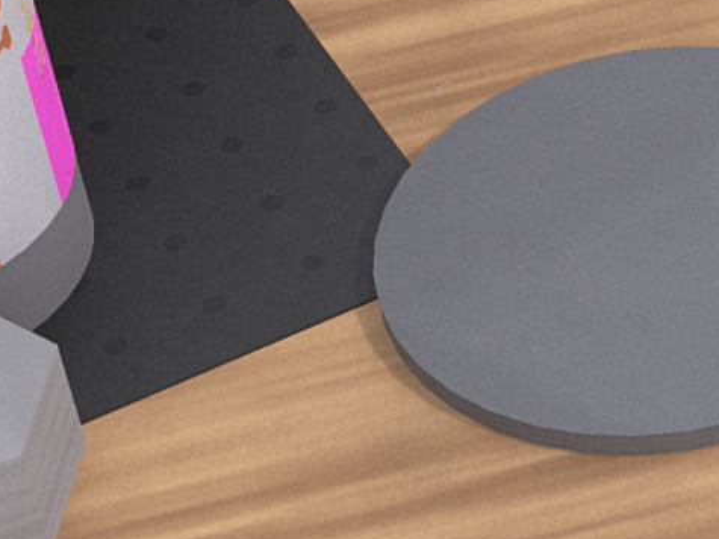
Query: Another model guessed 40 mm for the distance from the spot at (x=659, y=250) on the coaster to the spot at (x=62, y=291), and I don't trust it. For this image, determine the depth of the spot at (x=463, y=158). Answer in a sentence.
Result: Relative to the camera, the spot at (x=463, y=158) sits at a depth of 616 mm.
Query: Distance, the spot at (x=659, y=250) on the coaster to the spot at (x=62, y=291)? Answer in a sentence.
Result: The distance from the spot at (x=659, y=250) on the coaster to the spot at (x=62, y=291) is 93 mm.
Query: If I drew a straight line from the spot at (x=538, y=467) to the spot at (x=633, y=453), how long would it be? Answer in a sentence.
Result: A string stretched from the spot at (x=538, y=467) to the spot at (x=633, y=453) would measure 14 mm.
